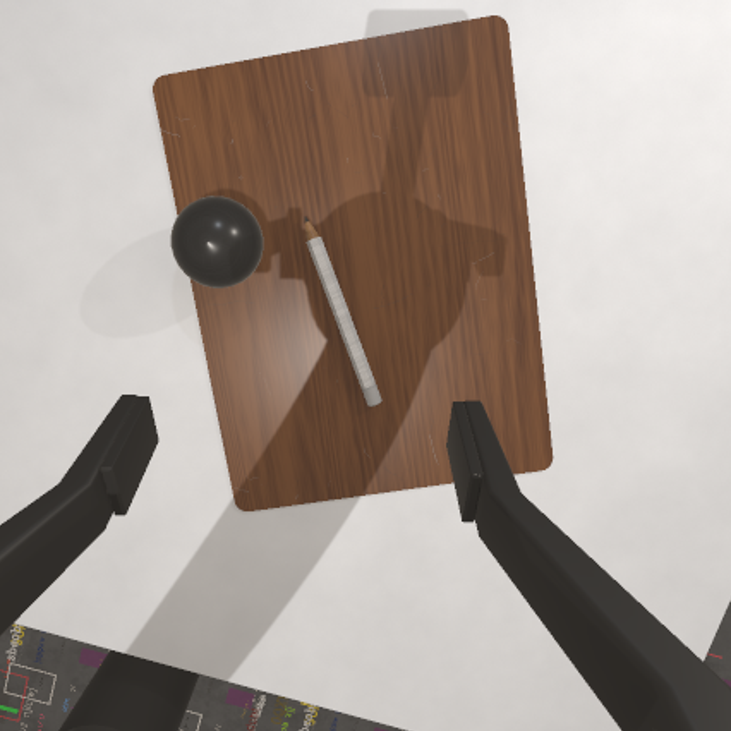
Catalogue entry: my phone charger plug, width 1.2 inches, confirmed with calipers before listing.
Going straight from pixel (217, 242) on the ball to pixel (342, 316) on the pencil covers 3.8 inches.
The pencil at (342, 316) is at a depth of 14.6 inches.
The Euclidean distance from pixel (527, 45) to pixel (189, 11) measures 8.6 inches.
